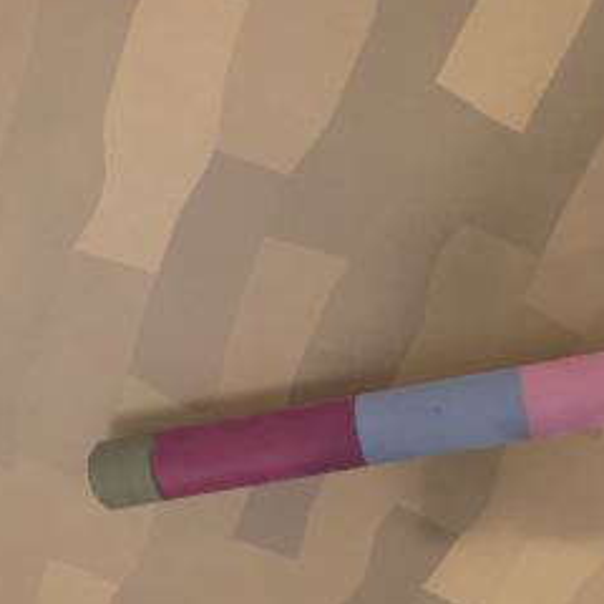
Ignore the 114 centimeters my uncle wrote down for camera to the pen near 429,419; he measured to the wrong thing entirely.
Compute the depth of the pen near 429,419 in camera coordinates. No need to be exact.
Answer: 13 centimeters.
